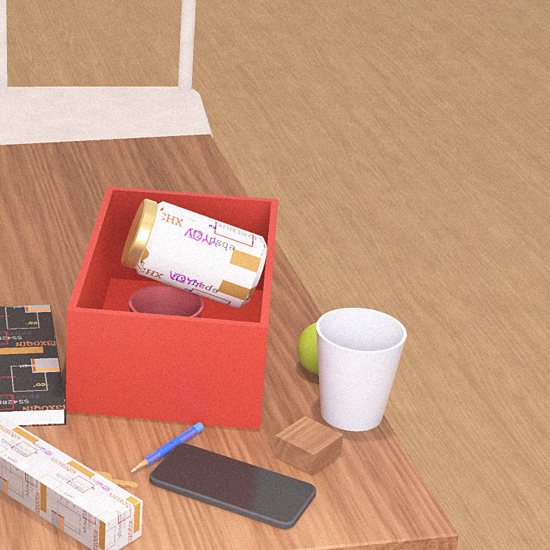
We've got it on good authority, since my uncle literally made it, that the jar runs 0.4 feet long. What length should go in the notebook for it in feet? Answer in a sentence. You said it's 0.4 feet.
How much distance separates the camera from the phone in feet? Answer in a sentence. It's 4 feet away.
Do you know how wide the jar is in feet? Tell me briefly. 0.2 feet wide.
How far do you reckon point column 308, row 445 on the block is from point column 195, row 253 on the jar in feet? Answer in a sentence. I get 0.7 feet.
